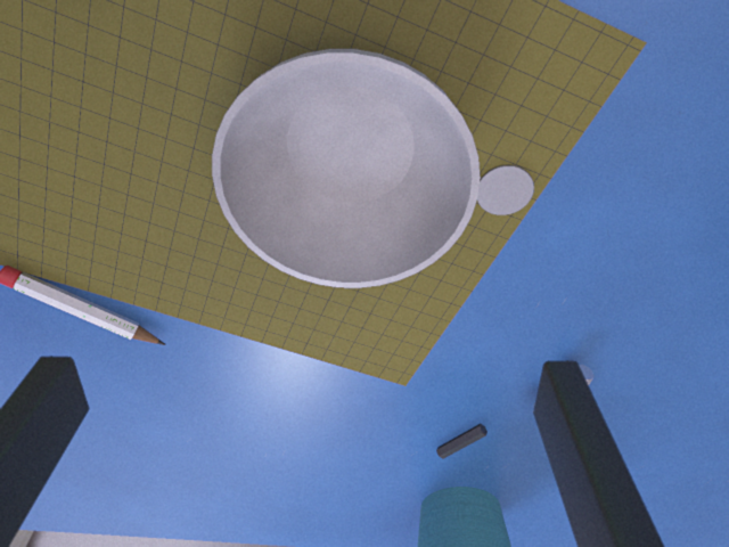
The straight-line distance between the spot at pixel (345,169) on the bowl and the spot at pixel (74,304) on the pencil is 6.7 in.
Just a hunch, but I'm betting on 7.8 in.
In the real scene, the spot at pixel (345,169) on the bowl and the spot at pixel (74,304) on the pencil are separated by 6.7 in, point to point.
